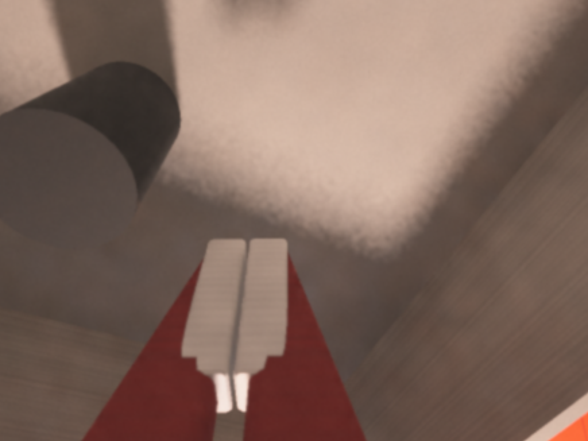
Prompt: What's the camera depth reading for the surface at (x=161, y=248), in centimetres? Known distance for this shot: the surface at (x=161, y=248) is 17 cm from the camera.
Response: 17 cm

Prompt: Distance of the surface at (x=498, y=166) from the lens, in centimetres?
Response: Approx. 16.1 cm

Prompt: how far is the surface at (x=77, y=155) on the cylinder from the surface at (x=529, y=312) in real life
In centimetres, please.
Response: Approx. 15 cm

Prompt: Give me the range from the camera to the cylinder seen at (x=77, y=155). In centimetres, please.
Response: Approx. 8.4 cm

